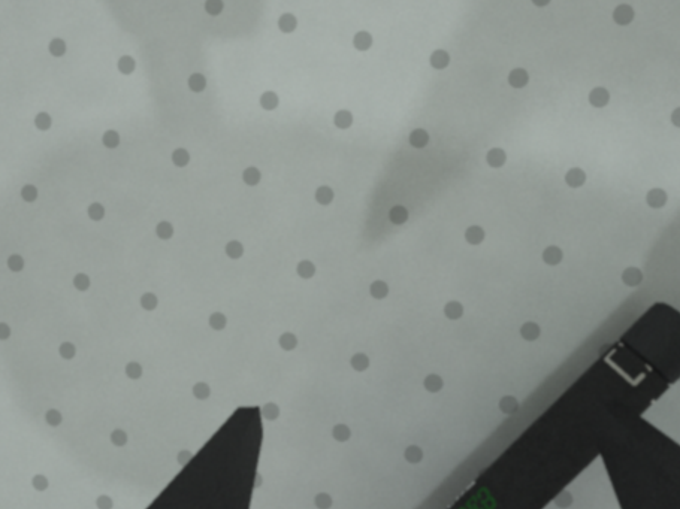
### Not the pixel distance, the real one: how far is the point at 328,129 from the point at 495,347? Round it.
About 7 cm

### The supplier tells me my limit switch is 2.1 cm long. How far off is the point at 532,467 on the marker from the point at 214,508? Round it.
About 7 cm

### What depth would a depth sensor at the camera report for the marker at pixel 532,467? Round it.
About 12 cm

